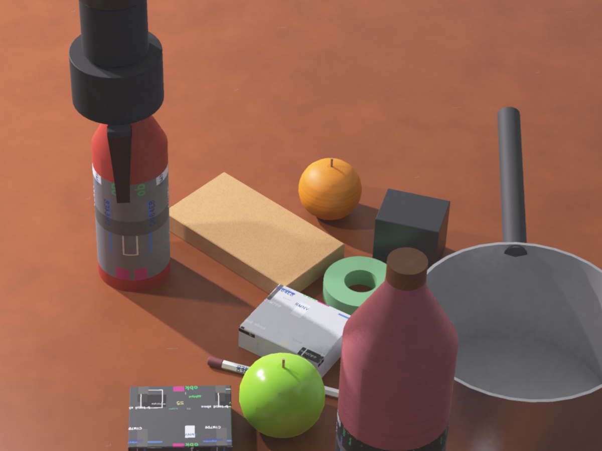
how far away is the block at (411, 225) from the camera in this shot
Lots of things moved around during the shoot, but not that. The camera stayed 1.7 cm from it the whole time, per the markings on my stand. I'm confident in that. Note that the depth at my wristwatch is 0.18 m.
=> 1.7 cm can't be right. It looks like about 1.74 m.
